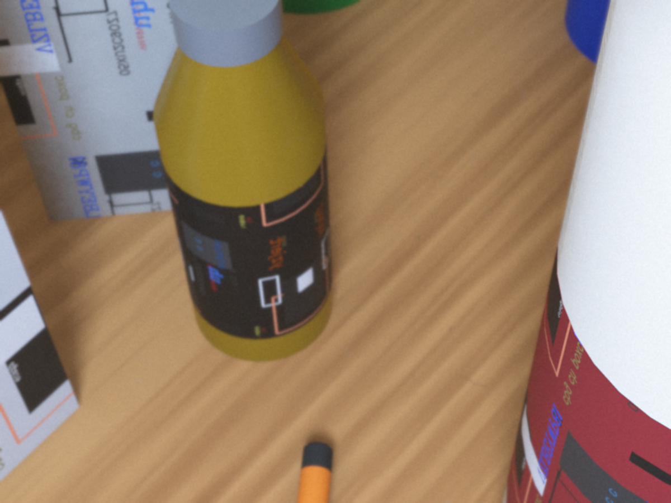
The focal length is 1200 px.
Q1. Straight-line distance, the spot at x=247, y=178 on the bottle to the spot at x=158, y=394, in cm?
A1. Estimated: 10.9 cm.

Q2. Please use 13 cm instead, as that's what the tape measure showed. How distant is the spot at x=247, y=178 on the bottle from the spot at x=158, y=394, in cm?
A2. It comes to 13 cm.

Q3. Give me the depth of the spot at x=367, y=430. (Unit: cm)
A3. Depth: 48.5 cm.

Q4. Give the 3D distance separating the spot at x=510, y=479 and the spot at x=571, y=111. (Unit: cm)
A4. 24.1 cm

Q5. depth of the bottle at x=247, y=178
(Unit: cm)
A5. Depth: 40.8 cm.

